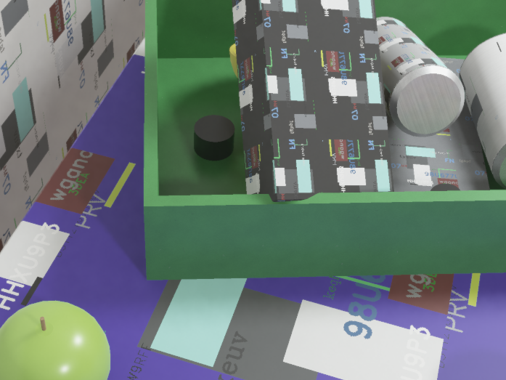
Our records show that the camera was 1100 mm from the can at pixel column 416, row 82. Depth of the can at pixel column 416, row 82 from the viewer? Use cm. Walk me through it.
Depth: about 110.0 cm (given)
No estimate is needed, so the answer is 110.0 cm.
